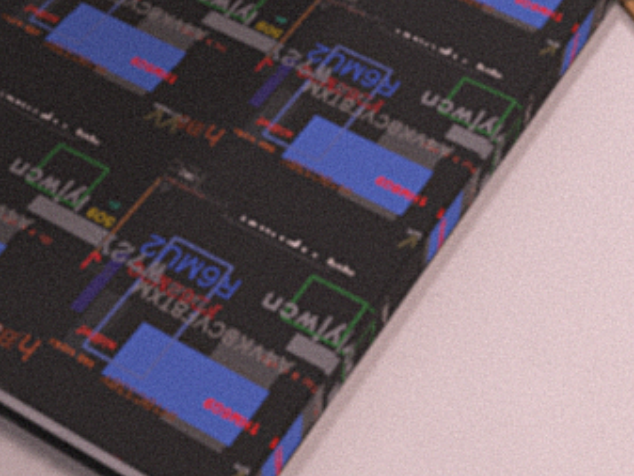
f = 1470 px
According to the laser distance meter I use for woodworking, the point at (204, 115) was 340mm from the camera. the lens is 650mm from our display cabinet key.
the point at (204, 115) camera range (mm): 340
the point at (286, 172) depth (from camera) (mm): 330
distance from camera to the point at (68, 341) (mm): 303
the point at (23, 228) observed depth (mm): 320
